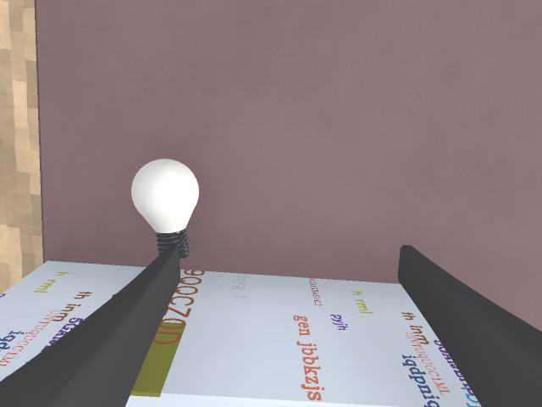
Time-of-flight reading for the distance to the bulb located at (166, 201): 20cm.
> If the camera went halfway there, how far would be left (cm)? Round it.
10cm.
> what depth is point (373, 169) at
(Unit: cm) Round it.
23cm.
